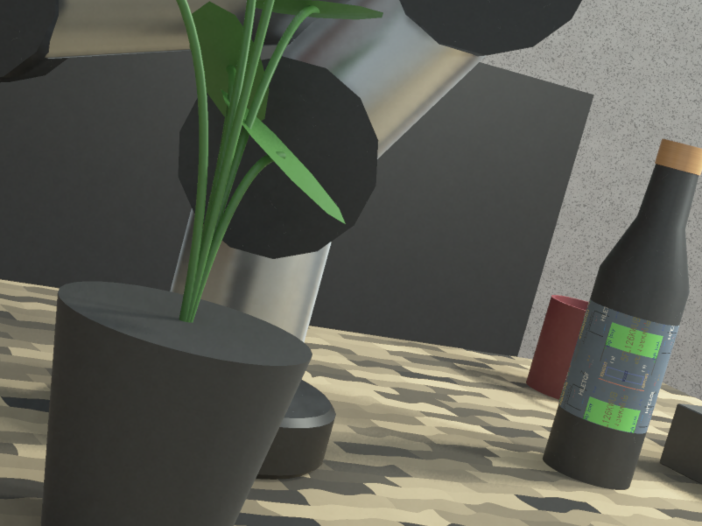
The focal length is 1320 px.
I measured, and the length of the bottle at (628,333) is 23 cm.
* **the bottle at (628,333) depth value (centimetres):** 85
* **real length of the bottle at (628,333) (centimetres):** 23
